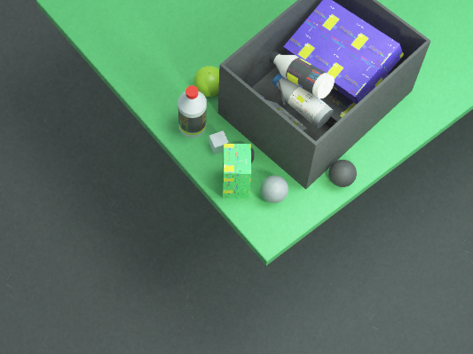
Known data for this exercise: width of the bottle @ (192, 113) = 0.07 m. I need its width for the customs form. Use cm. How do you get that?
Real span = 7.0 cm (as stated)
Answer: 7.0 cm
